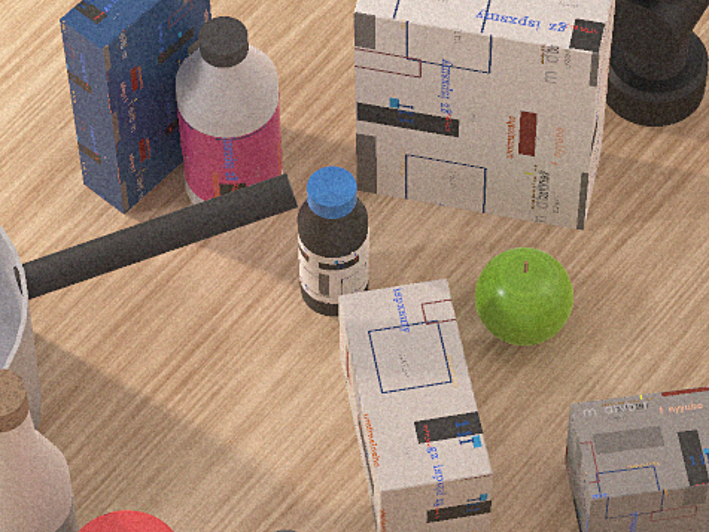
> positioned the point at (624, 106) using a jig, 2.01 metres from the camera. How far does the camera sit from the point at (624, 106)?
The camera is 2.01 metres from the point at (624, 106).
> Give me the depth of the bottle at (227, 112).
1.89 metres from the camera.
